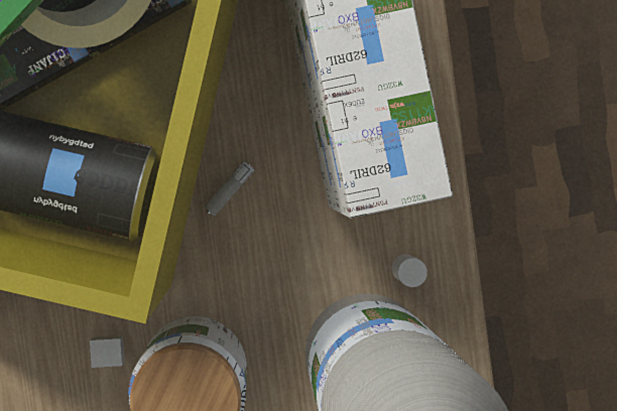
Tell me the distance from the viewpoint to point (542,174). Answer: About 149.3 centimeters
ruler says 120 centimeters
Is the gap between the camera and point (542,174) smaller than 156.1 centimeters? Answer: Yes
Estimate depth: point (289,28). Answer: About 54.7 centimeters
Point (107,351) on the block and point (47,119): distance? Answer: About 13.7 centimeters
